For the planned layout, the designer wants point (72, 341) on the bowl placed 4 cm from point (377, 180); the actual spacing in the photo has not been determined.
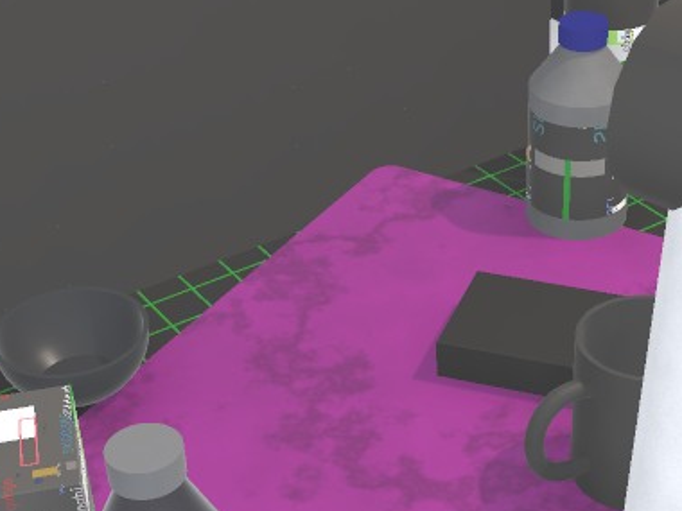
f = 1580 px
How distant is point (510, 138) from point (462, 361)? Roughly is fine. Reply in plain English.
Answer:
Straight-line distance, point (462, 361) to point (510, 138): 59 cm.
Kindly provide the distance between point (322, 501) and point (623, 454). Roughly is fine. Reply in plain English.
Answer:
In the real scene, point (322, 501) and point (623, 454) are separated by 16 cm, point to point.
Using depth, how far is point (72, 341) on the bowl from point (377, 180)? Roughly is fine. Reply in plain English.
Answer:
Between point (72, 341) on the bowl and point (377, 180), the distance is 26 cm.
